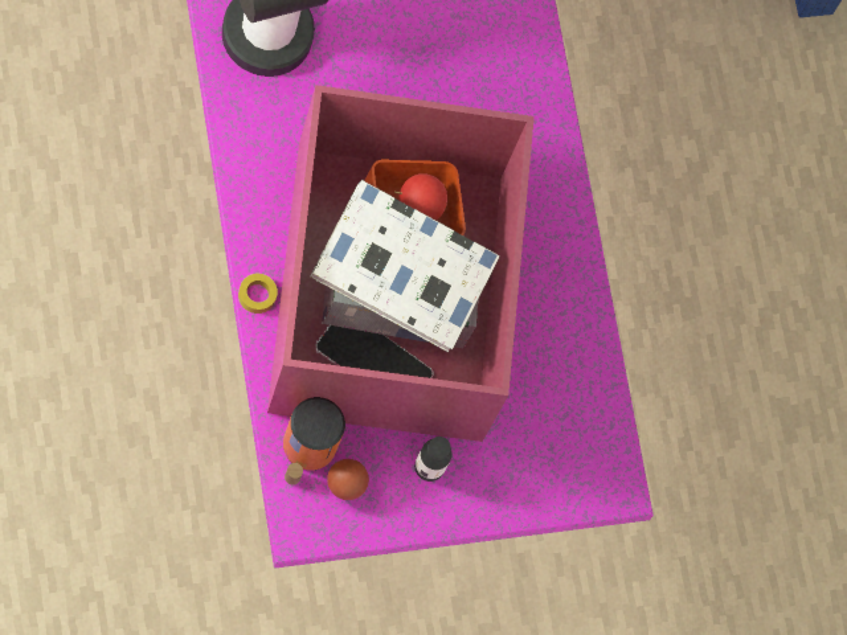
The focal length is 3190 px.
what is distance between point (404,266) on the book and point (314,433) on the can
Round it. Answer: 25 centimetres
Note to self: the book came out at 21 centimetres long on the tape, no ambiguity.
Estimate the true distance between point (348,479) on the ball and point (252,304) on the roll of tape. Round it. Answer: 29 centimetres
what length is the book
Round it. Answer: 21 centimetres
